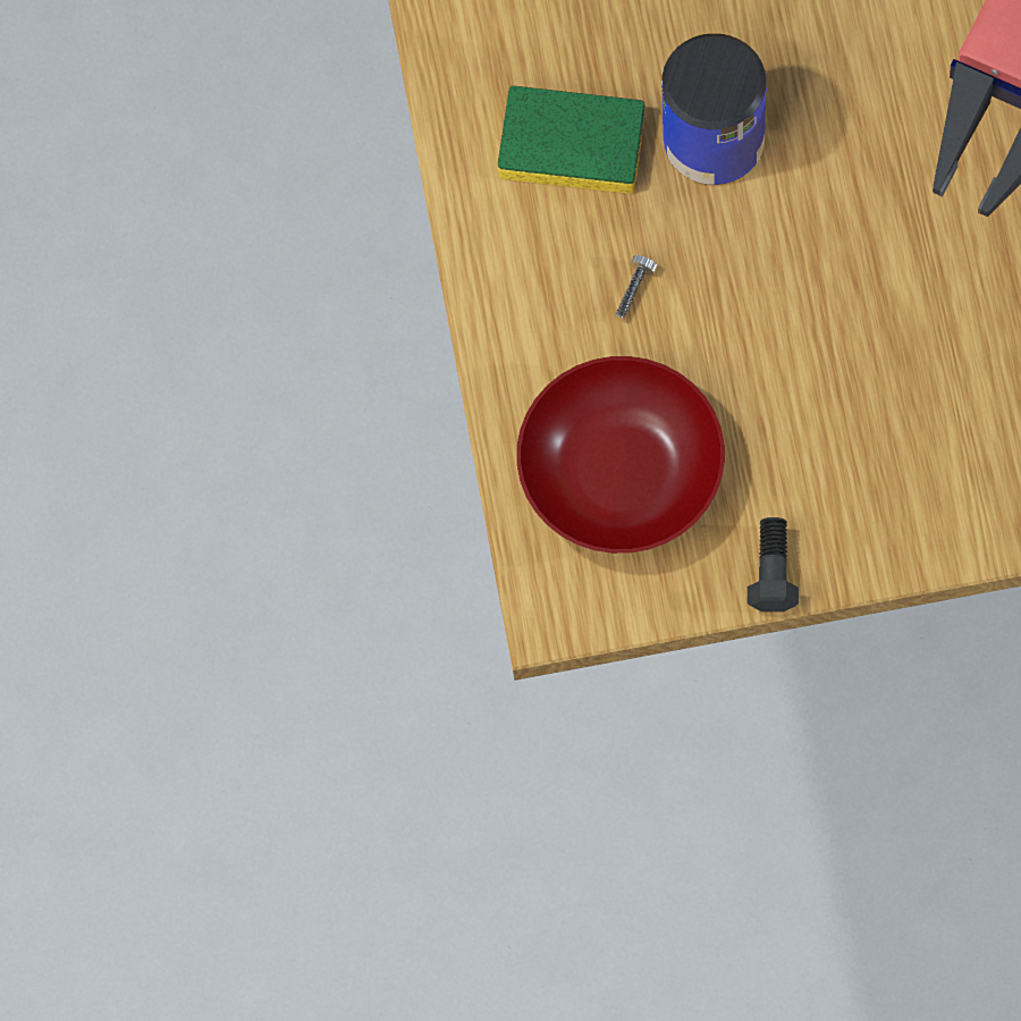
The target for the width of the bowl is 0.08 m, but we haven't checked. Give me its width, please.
0.15 m
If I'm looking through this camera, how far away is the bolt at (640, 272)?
2.93 m
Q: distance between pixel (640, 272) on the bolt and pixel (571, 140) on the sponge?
0.11 m
